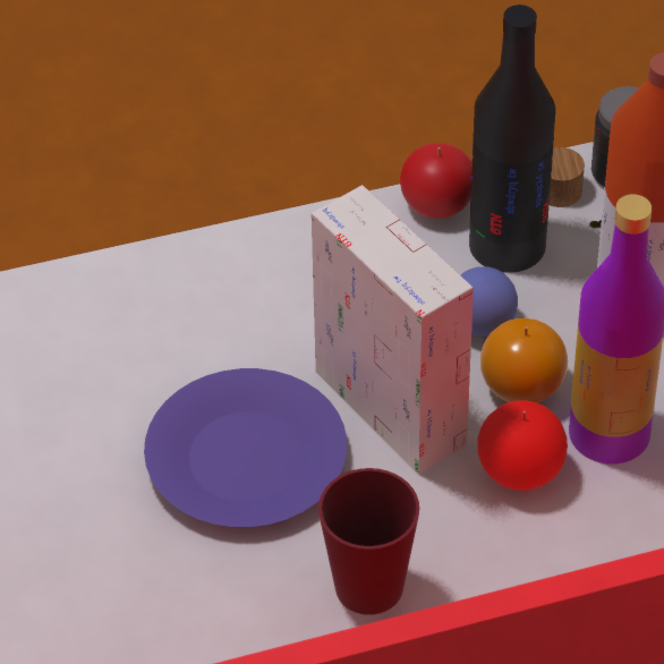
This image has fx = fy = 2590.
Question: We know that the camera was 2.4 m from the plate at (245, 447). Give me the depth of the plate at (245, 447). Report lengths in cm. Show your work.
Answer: Depth ≈ 240.0 cm, as given
So the depth is 240.0 cm.
